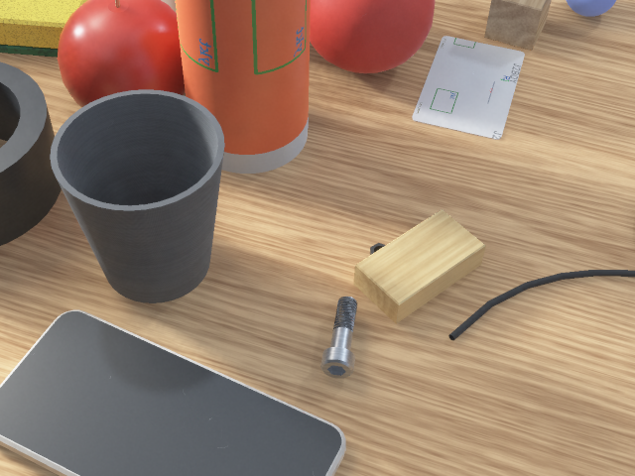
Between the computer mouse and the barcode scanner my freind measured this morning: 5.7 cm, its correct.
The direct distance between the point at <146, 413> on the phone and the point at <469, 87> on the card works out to 29.1 cm.
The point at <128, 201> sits 49 cm from the camera.
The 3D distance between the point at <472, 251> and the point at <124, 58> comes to 21.1 cm.
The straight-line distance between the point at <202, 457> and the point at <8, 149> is 18.7 cm.
